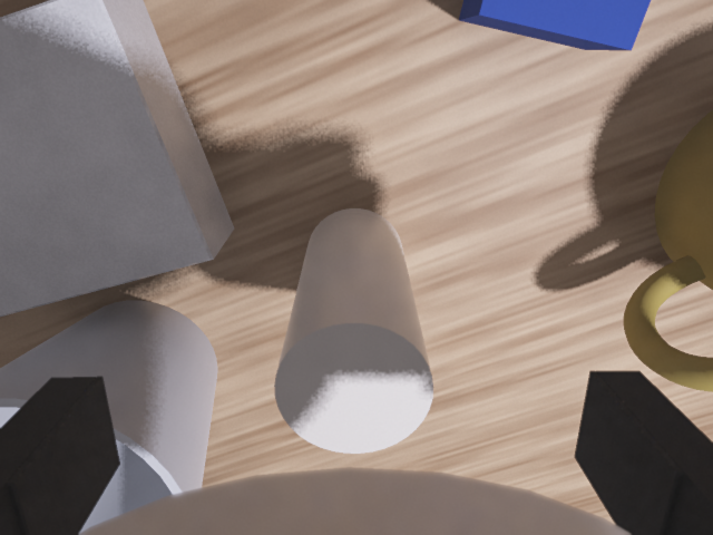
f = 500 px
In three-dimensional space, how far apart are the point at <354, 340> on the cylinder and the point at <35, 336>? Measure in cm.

17.5 cm.

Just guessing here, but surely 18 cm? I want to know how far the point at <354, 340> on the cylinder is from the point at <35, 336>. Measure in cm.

17.5 cm.

